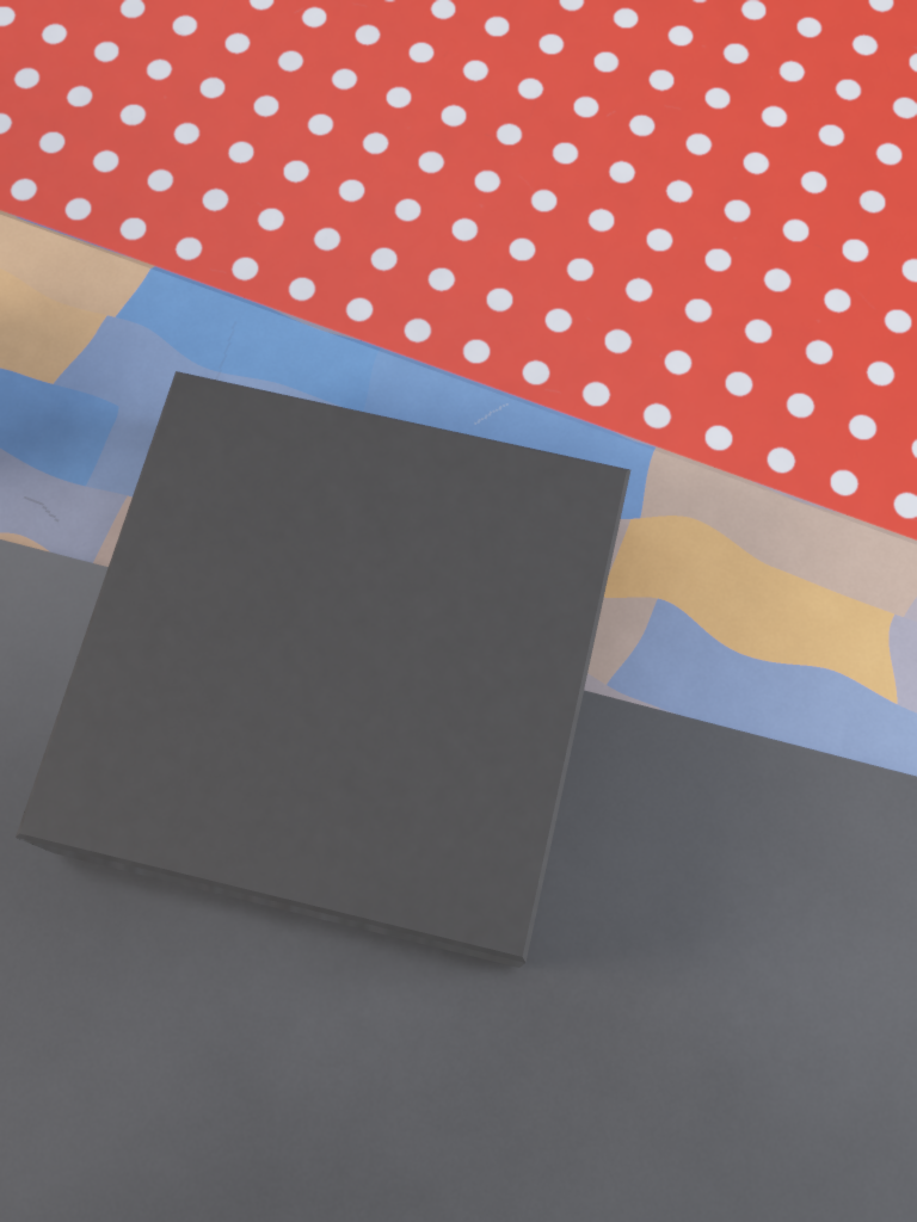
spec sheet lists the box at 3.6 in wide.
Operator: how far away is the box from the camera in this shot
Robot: In camera coordinates, the box has a depth of 9.1 in.
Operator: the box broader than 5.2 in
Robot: no
